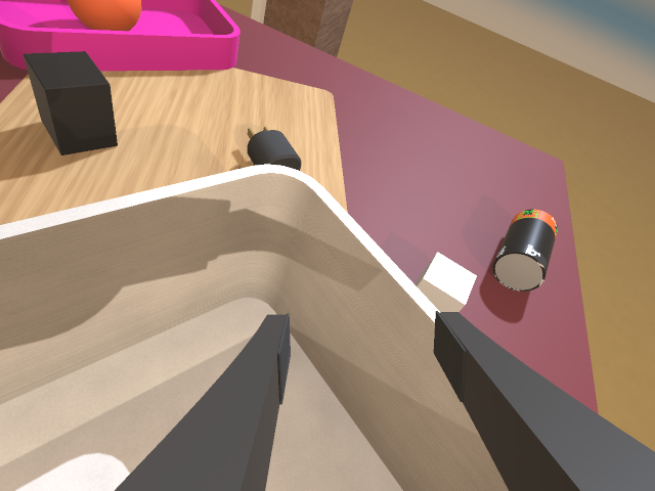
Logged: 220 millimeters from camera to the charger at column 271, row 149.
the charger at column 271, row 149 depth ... 220 millimeters.
